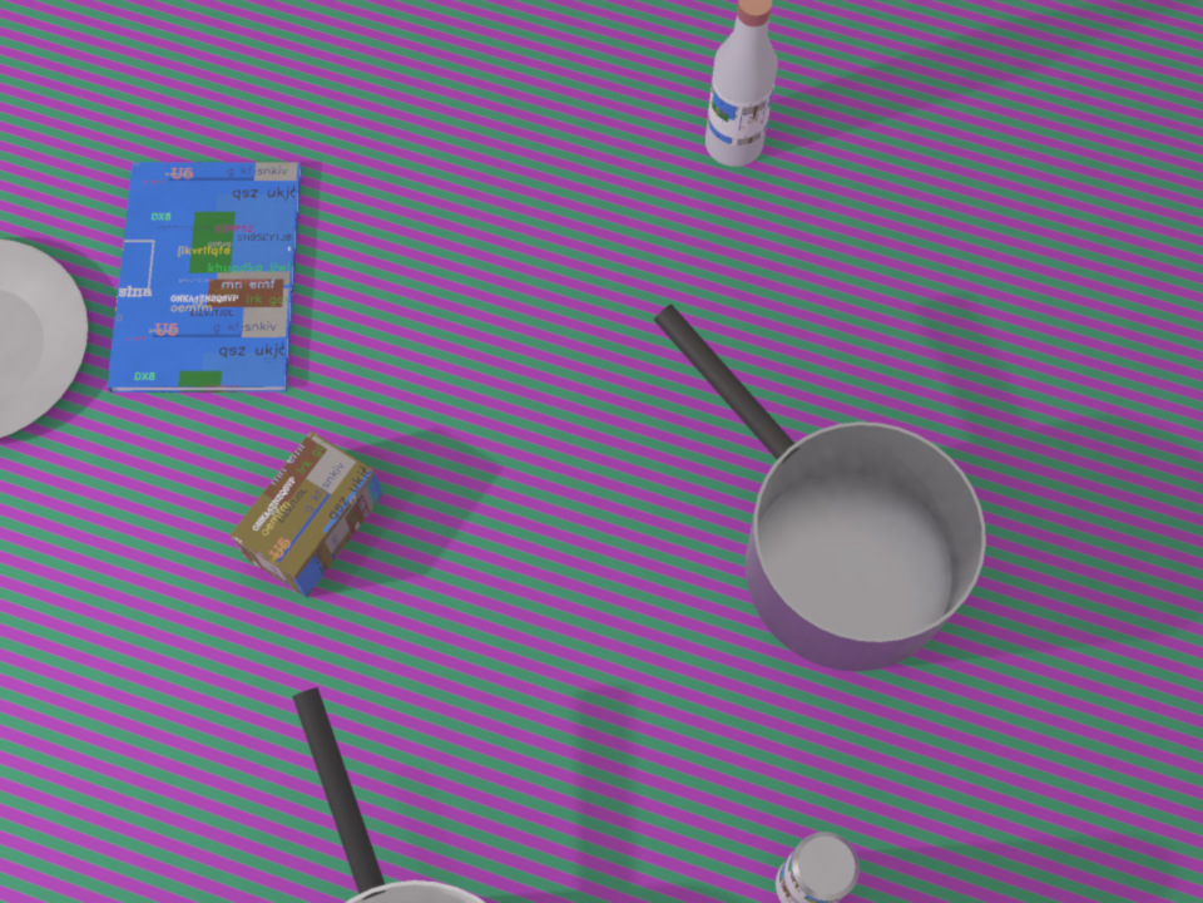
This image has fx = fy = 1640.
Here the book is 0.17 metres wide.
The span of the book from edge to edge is 0.17 metres.
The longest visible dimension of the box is 0.13 metres.
